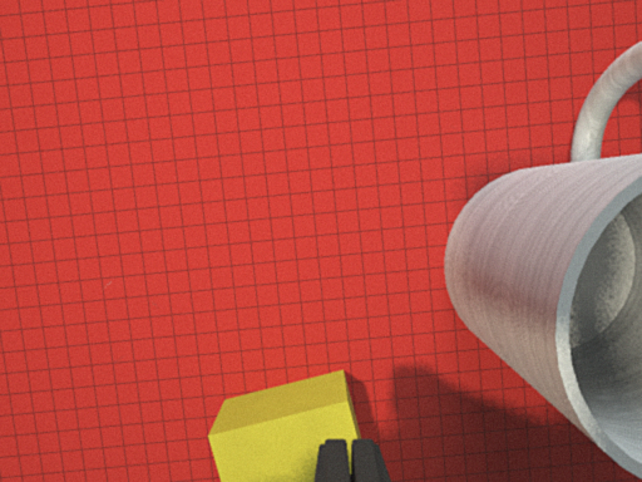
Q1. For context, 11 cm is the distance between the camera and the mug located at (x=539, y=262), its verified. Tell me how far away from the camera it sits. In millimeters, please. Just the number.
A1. 110

